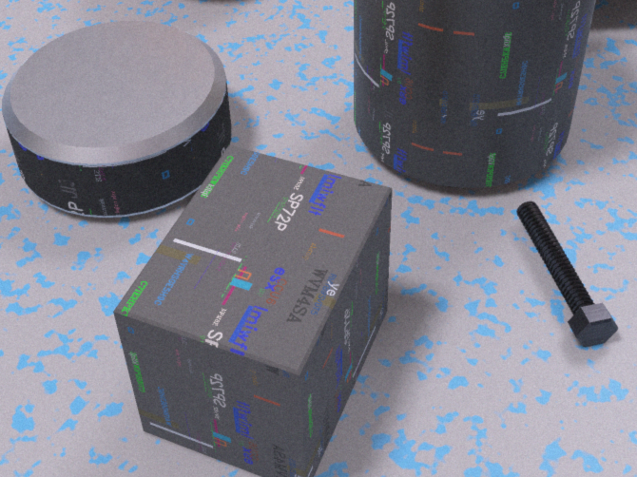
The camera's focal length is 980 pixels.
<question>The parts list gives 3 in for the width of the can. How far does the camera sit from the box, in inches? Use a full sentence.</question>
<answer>The distance between the lens and the box is 9.4 in.</answer>
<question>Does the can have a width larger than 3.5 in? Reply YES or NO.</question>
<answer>NO</answer>
